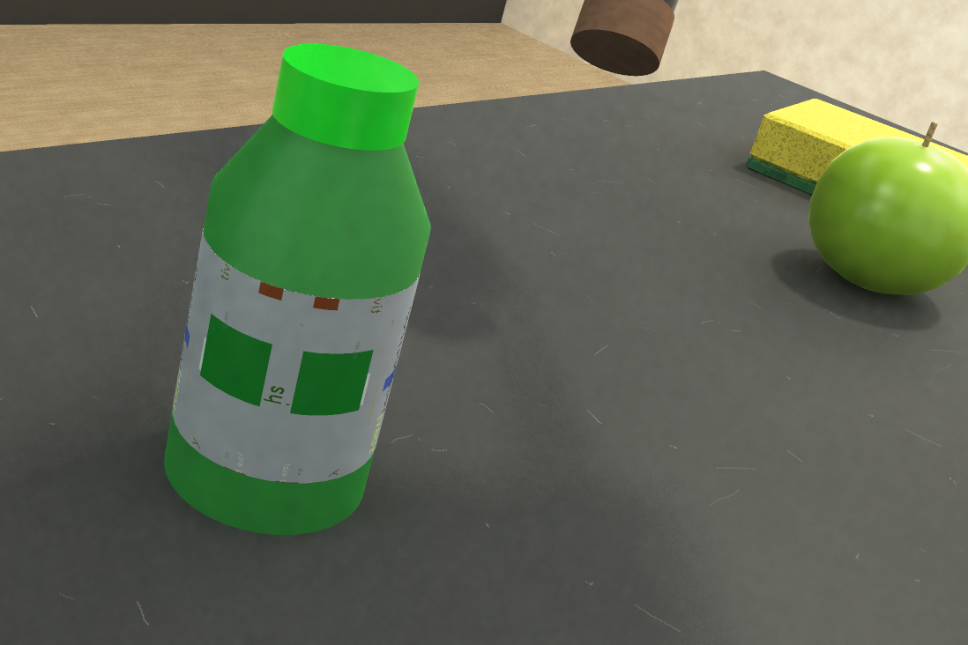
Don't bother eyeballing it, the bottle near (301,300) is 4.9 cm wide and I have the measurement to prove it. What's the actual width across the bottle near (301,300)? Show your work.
Physical size ≈ 4.9 cm (your figure)
No estimate is needed, so the answer is 4.9 cm.
